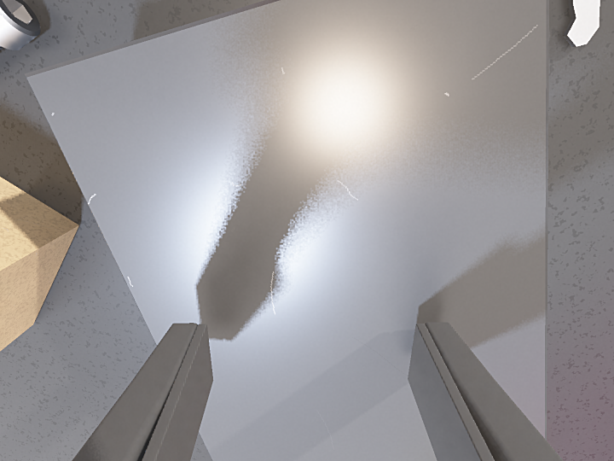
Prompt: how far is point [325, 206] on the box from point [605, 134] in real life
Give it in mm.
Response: Approx. 82 millimetres.

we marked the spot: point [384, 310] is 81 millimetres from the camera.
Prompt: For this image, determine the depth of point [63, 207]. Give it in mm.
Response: Approx. 120 millimetres.

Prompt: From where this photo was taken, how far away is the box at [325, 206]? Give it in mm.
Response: Approx. 73 millimetres.

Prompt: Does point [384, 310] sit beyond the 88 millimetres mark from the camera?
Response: No.

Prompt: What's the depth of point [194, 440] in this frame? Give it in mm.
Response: Approx. 67 millimetres.

